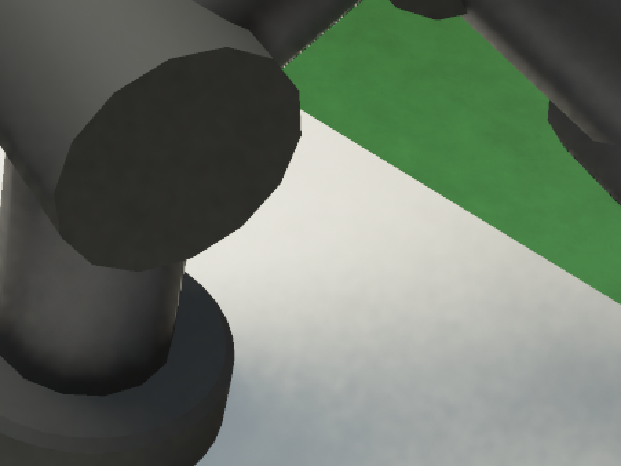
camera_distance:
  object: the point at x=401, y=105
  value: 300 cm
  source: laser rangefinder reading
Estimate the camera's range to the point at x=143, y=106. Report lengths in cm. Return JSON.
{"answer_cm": 76.9}
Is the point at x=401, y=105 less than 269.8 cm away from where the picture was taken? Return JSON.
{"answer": false}
